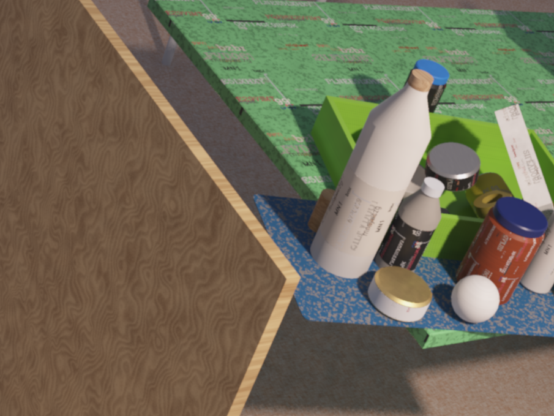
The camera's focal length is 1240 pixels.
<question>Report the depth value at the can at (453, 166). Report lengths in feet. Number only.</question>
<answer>6.4</answer>
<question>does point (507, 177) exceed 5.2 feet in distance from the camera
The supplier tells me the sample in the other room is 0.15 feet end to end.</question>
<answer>yep</answer>
